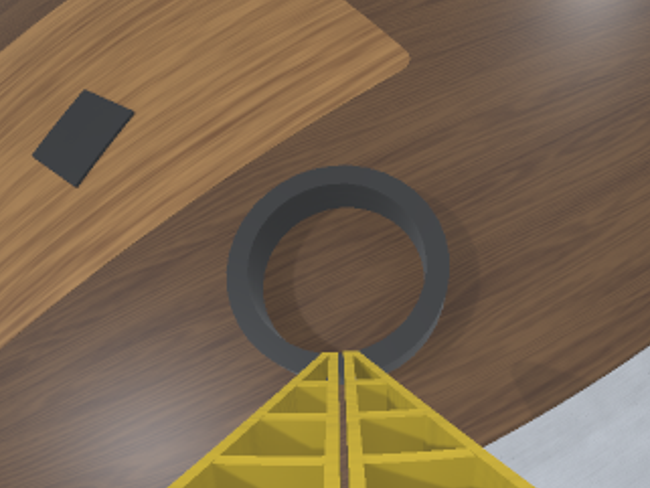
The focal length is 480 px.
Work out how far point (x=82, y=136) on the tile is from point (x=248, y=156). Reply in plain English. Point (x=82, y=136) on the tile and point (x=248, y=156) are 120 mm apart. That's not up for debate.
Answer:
Taking depth into account, point (x=82, y=136) on the tile and point (x=248, y=156) are 120 mm apart.
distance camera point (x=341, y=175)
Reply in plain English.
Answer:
The z-distance from the camera to point (x=341, y=175) is 205 mm.
